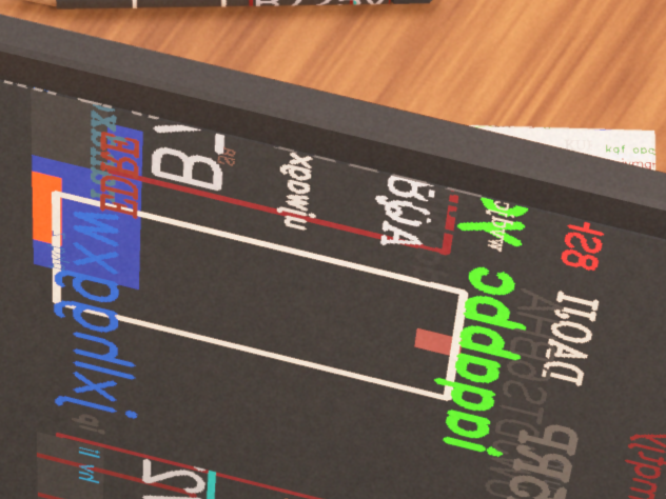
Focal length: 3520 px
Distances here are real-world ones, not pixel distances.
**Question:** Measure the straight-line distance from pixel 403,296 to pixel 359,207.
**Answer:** 25 millimetres

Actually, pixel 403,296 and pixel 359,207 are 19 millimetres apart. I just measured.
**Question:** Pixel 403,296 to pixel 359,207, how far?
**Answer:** 19 millimetres

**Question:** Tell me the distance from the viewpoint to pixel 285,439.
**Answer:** 516 millimetres

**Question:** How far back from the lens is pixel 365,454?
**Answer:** 513 millimetres

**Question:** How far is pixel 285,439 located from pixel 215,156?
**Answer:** 65 millimetres

